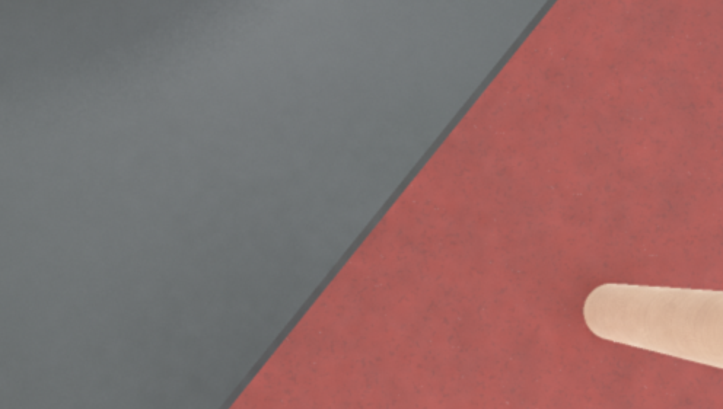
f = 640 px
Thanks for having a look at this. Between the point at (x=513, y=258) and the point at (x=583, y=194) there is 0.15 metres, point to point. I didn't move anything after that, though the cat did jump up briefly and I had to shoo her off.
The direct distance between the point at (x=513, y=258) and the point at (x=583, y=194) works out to 0.15 metres.
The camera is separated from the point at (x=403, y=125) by 0.151 metres.
